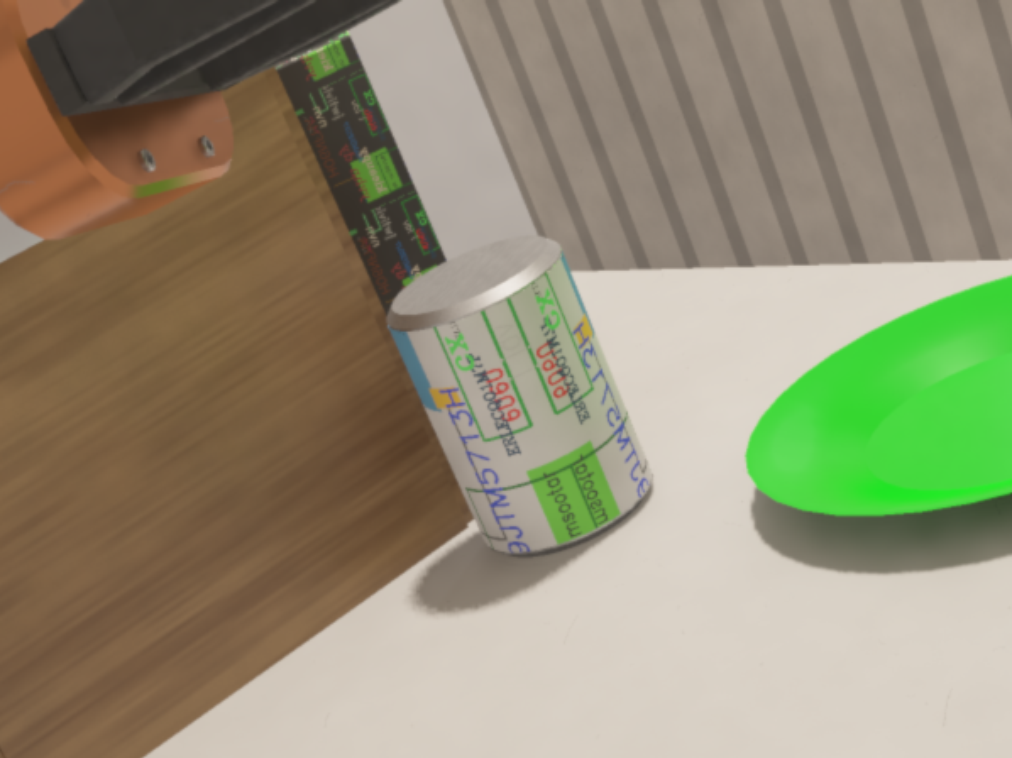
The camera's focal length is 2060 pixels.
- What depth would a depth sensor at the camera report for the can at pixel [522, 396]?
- approximately 0.788 m
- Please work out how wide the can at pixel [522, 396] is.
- approximately 0.071 m
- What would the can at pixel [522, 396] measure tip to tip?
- approximately 0.123 m
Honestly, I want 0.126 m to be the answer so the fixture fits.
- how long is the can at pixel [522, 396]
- approximately 0.123 m
